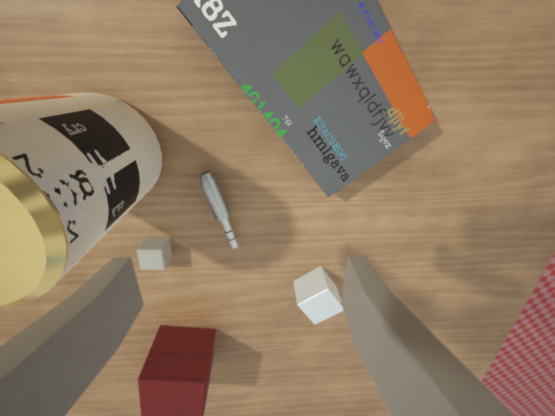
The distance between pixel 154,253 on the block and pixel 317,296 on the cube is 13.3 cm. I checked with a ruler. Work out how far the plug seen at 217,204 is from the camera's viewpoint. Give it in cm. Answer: 19.3 cm.
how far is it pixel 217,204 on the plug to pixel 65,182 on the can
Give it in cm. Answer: 10.3 cm.
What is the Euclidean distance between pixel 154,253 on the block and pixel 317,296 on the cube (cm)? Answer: 13.3 cm.
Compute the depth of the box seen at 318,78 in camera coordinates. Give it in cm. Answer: 15.1 cm.
